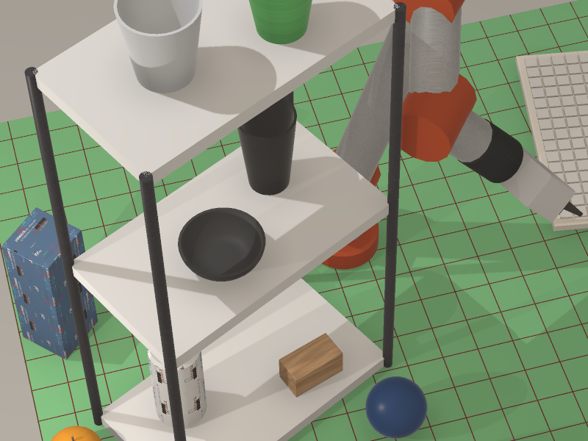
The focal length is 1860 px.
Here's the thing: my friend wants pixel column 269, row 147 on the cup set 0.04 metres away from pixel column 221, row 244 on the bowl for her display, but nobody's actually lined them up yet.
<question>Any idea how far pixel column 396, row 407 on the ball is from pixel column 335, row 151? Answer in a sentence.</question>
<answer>Measured point to point, pixel column 396, row 407 on the ball and pixel column 335, row 151 are 0.35 metres apart.</answer>
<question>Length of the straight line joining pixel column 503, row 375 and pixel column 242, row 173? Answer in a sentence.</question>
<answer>Measured in 3D, the distance from pixel column 503, row 375 to pixel column 242, row 173 is 0.45 metres.</answer>
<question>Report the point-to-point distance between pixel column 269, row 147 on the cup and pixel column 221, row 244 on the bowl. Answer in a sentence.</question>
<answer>The vector from pixel column 269, row 147 on the cup to pixel column 221, row 244 on the bowl has a length of 0.12 metres.</answer>
